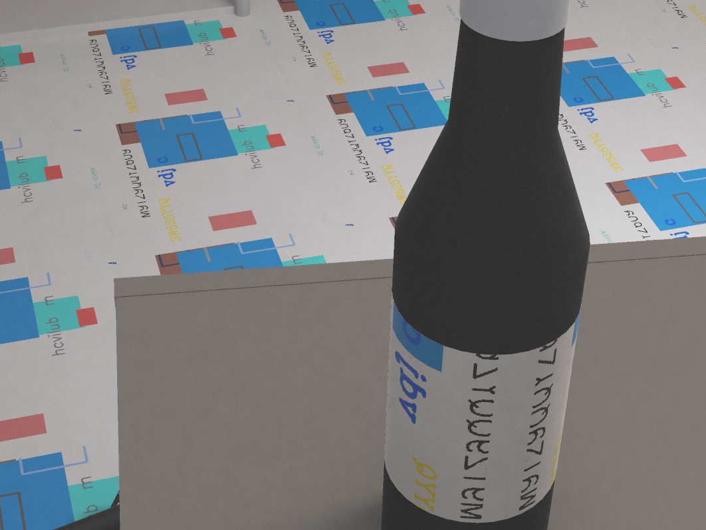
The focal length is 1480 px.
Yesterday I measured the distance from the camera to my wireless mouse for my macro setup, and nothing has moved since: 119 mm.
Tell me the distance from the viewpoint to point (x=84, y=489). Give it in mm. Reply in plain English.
The scene depth at point (x=84, y=489) is 1317 millimetres.
